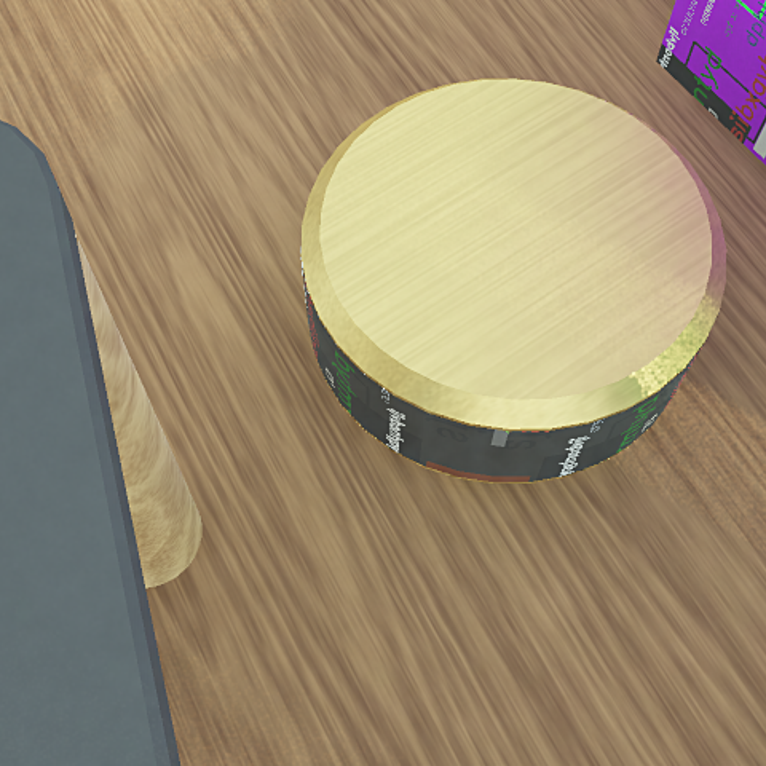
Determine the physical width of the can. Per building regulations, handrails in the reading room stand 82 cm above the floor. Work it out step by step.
Depth ≈ 19.9 cm
Opposite edges: (304, 280), (725, 280)
Span in pixels = 725 − 304 = 421 px
Focal length ≈ 1020 px
True span = depth × span in pixels / focal length = 19.9 × 421 / 1020 = 8.2 cm
